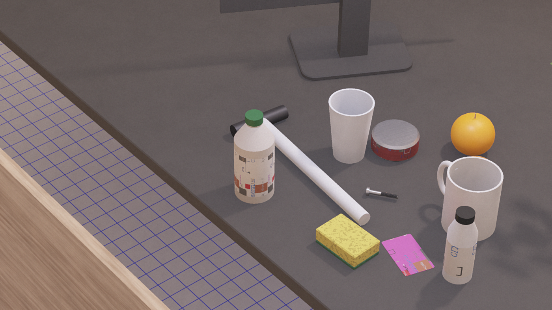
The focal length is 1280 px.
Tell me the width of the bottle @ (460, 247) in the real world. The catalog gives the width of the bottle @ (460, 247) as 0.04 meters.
0.04 meters
